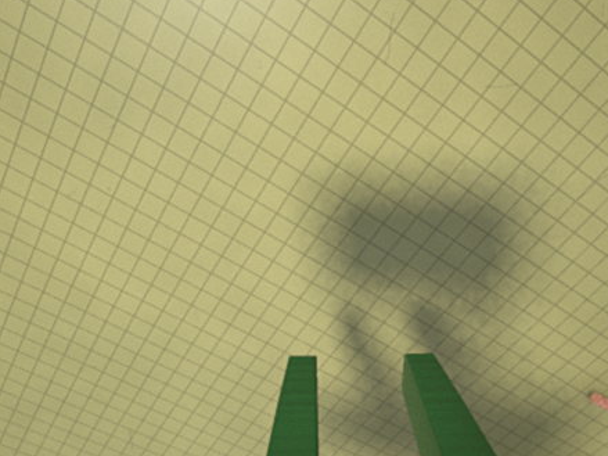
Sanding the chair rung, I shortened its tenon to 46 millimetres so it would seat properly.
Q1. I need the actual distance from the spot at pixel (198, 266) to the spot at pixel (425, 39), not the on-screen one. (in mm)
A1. It comes to 115 millimetres.

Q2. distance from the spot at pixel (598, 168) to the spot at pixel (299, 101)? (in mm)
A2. roughly 109 millimetres

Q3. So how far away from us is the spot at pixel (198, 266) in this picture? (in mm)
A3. It's about 143 millimetres away.

